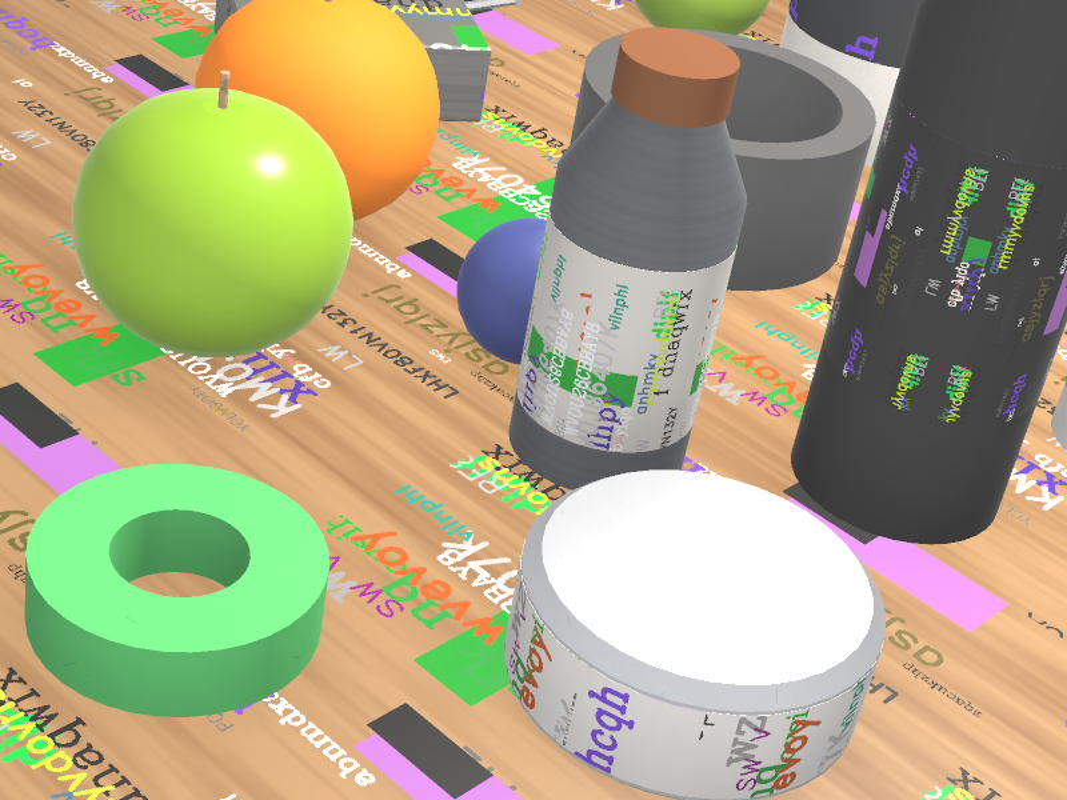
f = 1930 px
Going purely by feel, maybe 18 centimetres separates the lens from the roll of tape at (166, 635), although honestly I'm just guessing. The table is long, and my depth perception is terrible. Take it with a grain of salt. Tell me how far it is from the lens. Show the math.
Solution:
Physical size ≈ 6.6 cm
Opposite edges: (26, 590), (326, 590)
Size in pixels = 326 − 26 = 300 px
Depth = focal length × physical size / size in pixels = 1930 × 6.6 / 300 = 42.5 cm
